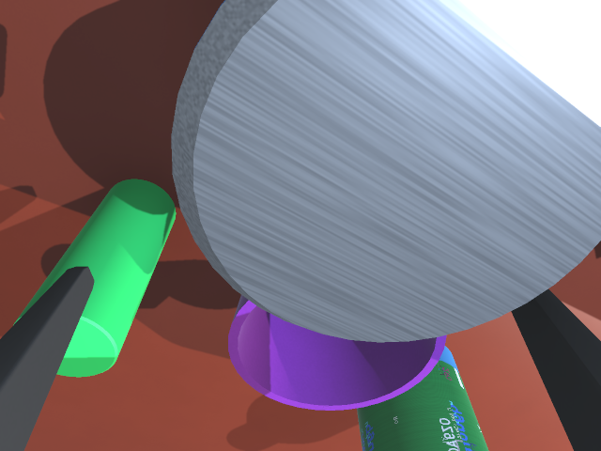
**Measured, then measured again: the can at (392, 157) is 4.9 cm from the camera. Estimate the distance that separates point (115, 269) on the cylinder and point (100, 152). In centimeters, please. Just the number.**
5.2

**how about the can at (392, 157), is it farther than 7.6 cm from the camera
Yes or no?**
no

